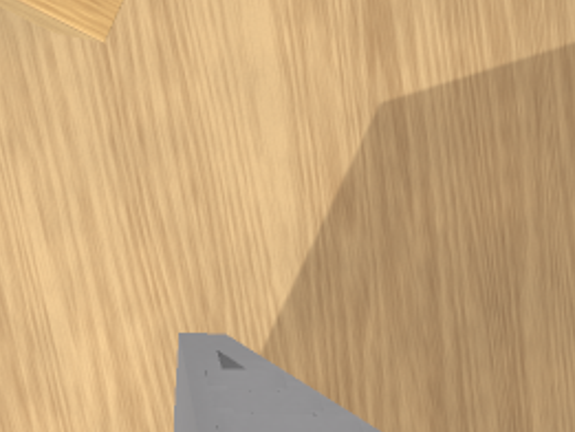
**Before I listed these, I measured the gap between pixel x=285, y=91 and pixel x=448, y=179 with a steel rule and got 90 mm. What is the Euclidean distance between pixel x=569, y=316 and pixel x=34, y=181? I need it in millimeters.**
268 mm

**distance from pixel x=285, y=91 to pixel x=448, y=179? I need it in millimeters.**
90 mm

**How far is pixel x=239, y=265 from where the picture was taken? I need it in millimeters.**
403 mm

